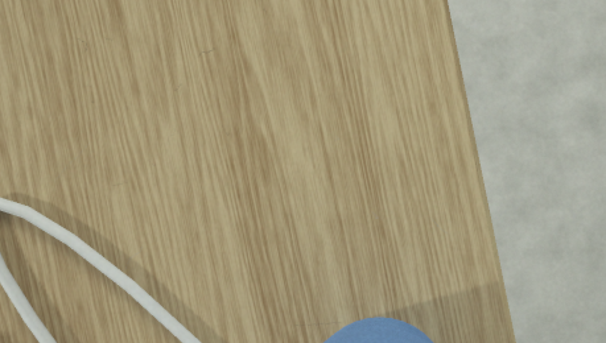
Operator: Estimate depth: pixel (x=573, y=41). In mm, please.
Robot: Its depth is about 1119 millimeters.
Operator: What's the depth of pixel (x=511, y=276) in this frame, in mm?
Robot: 1129 millimeters, roughly.
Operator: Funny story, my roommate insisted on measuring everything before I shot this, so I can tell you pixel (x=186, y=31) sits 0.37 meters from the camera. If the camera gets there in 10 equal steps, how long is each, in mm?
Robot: Going by the figure you gave, it's 37 millimeters.
